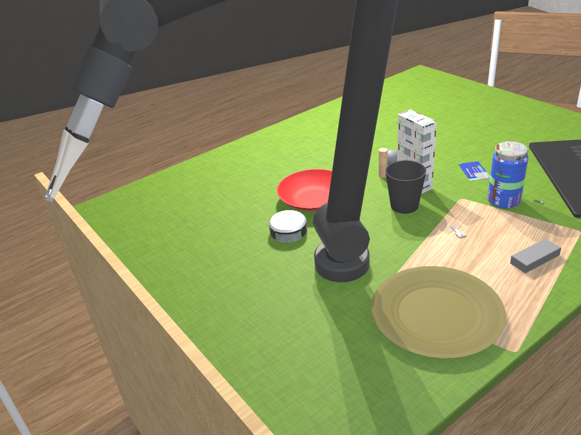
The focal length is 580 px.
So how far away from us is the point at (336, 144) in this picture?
Depth: 1050 mm.
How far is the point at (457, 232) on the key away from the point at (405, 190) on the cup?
Straight line: 147 mm.
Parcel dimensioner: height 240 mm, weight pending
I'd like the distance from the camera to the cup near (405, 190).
1294 mm from the camera.
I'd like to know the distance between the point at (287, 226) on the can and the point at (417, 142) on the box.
Around 362 mm.
